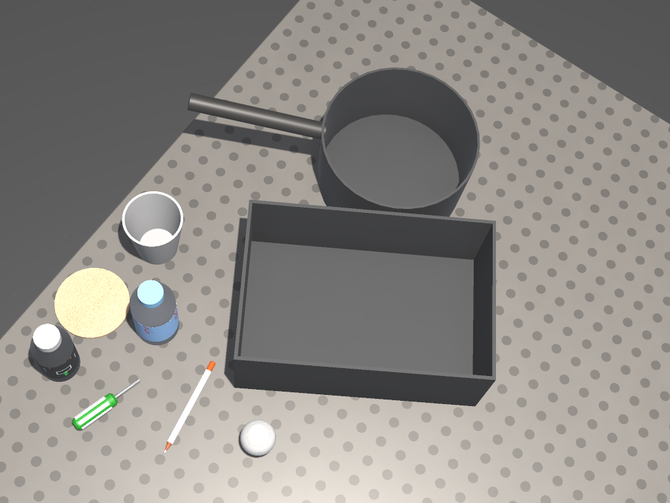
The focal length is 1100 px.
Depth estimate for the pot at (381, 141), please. 1.49 metres
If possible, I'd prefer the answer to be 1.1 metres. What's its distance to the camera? 1.49 metres
